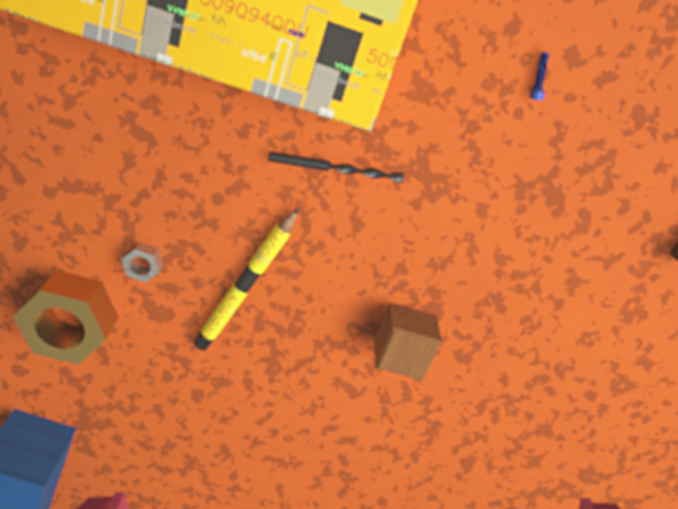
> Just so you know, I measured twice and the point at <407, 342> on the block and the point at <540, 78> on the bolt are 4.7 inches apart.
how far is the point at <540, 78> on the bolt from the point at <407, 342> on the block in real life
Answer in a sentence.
A straight line from the point at <407, 342> on the block to the point at <540, 78> on the bolt would be 4.7 inches long.
